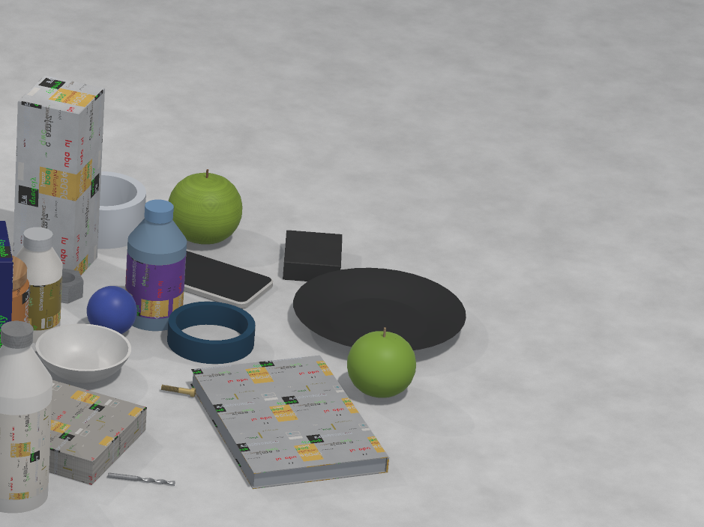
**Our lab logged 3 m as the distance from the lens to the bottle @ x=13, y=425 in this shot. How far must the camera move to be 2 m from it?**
1 m

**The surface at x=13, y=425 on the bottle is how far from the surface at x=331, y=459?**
0.34 m

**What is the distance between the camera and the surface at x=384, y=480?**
3.15 m

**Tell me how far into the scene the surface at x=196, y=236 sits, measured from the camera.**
3.54 m

